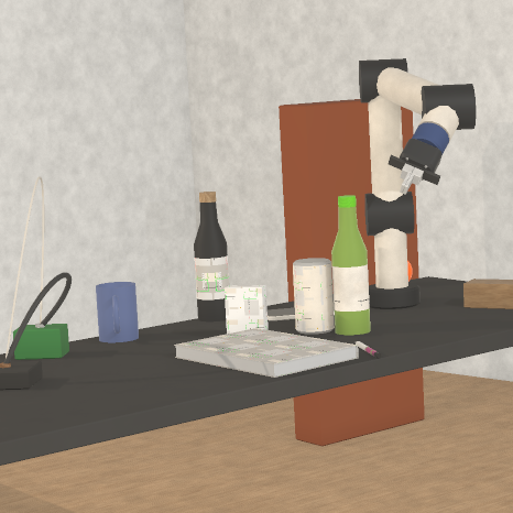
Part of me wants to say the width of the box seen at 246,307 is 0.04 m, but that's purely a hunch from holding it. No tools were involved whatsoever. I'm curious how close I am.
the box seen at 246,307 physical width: 0.07 m
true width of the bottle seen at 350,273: 0.06 m
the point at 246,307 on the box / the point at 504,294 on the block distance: 0.49 m
